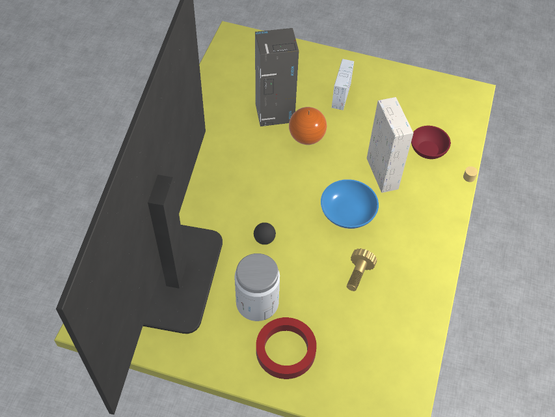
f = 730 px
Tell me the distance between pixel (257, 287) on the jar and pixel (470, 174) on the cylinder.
55 centimetres.
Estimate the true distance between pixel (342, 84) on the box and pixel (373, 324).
53 centimetres.
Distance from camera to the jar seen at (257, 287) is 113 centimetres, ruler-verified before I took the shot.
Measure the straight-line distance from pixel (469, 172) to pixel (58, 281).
118 centimetres.
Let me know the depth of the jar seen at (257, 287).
113 centimetres.
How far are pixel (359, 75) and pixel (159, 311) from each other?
67 centimetres.
